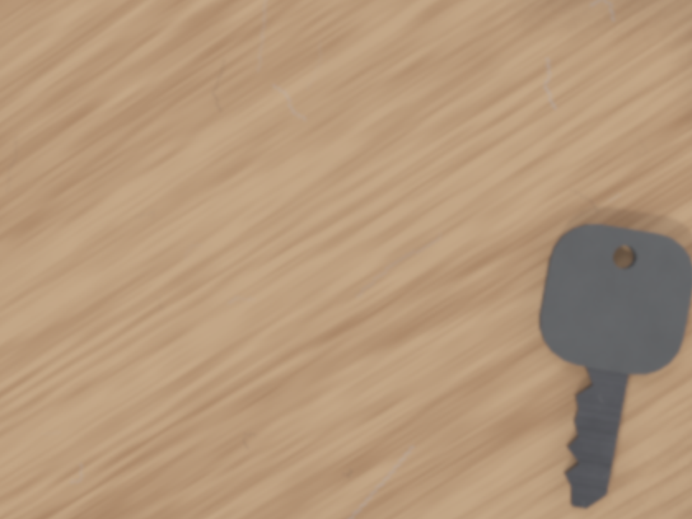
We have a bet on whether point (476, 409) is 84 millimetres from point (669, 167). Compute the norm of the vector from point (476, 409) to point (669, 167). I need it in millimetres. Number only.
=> 53
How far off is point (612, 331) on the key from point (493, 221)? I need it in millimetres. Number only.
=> 28
